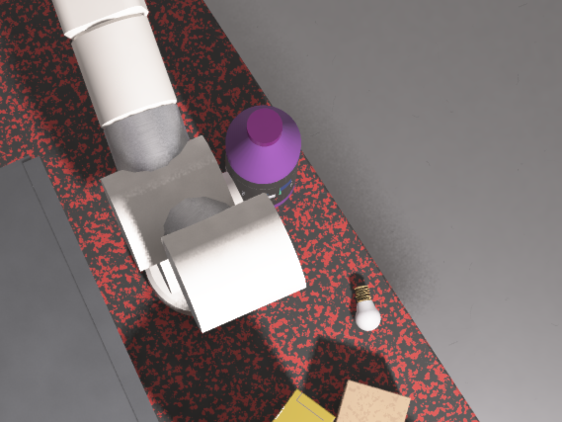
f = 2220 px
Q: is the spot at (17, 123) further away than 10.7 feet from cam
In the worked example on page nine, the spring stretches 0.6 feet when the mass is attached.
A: no
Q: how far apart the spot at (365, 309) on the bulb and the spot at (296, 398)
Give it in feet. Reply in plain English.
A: Estimated: 0.6 feet.
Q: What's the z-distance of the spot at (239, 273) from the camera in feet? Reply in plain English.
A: 5.3 feet, roughly.
